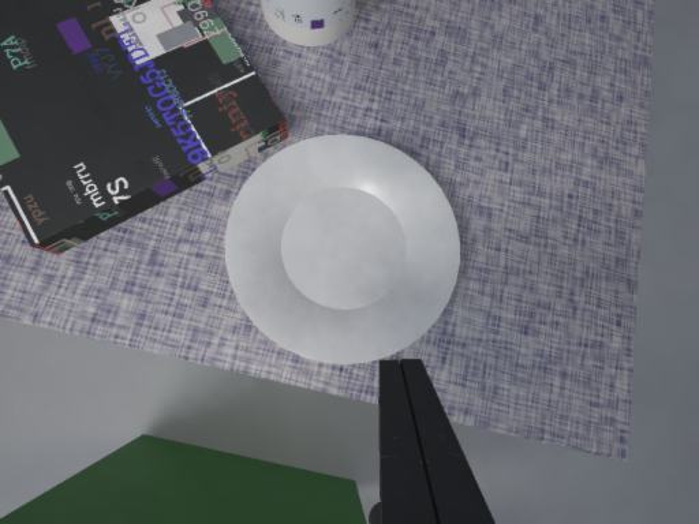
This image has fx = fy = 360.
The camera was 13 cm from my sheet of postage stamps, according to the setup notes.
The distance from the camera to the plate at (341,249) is 22.6 cm.
